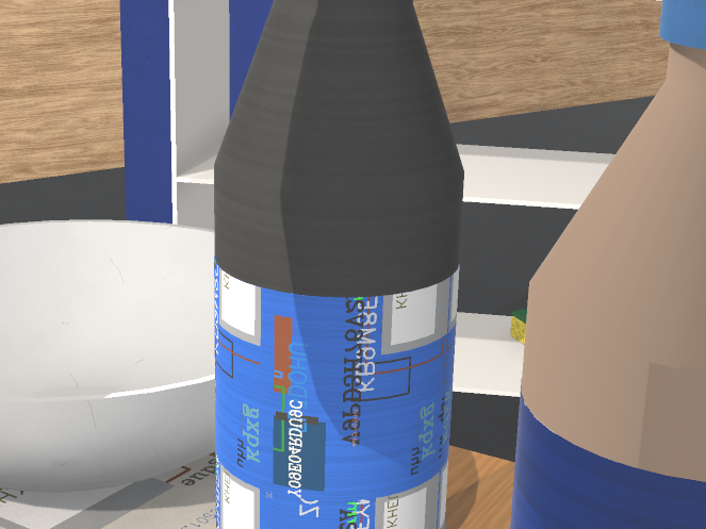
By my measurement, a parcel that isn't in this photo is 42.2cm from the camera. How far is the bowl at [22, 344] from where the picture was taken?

~54.1cm

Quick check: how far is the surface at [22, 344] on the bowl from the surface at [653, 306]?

~37.2cm

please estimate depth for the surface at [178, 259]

~55.8cm

